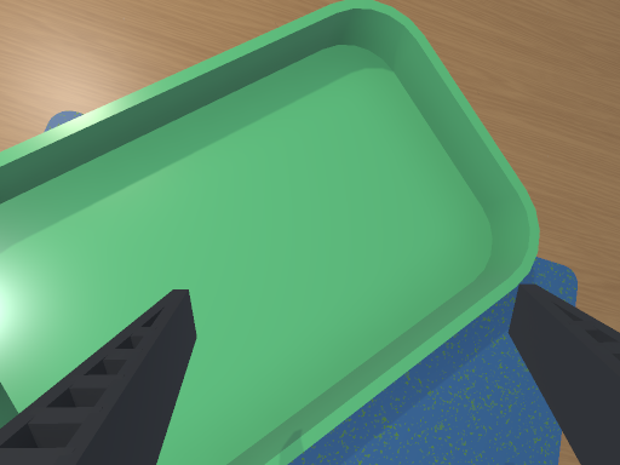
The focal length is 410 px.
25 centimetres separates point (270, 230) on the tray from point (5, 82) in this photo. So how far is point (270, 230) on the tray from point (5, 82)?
25 centimetres

